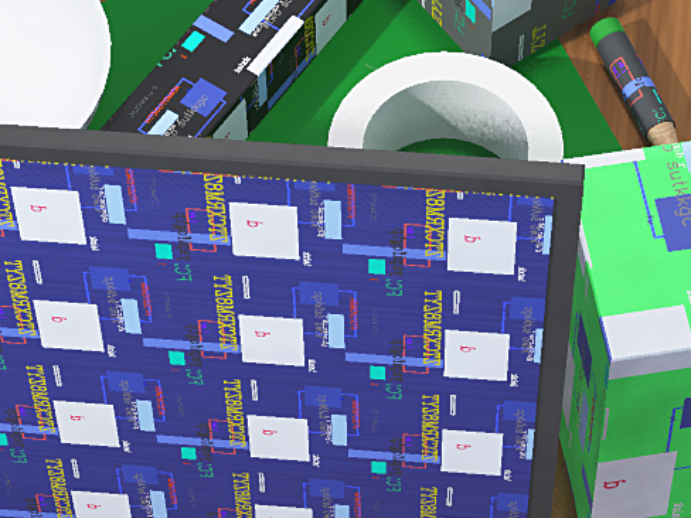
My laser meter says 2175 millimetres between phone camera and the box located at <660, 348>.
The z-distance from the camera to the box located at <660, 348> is 2175 millimetres.
